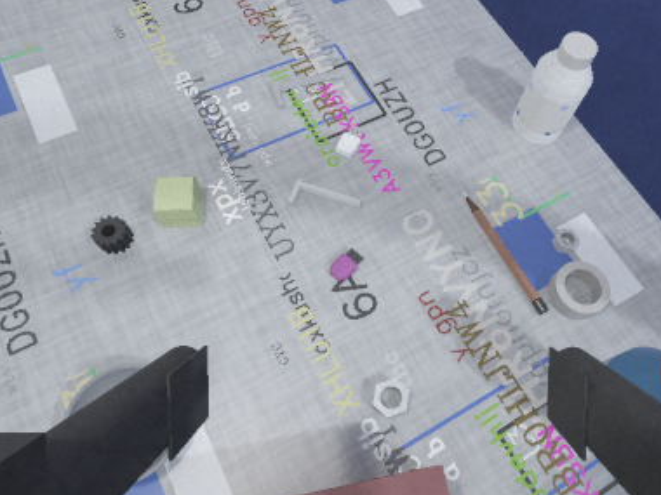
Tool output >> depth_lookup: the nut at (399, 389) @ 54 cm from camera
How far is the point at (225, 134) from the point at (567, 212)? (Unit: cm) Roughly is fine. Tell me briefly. 45 cm
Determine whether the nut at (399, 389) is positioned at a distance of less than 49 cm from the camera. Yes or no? no
